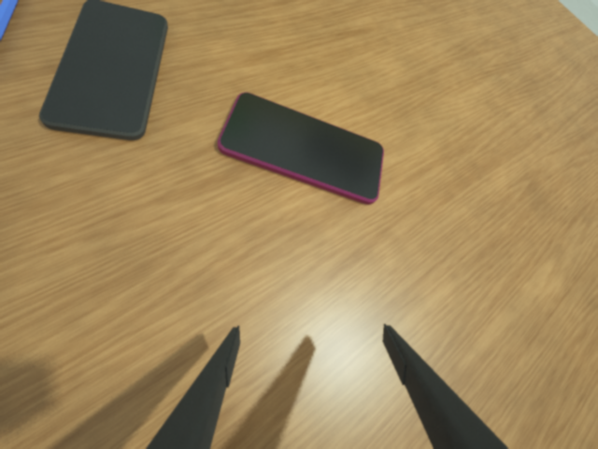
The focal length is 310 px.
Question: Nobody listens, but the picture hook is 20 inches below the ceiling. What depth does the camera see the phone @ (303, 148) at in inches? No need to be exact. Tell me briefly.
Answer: About 11 inches from the camera.

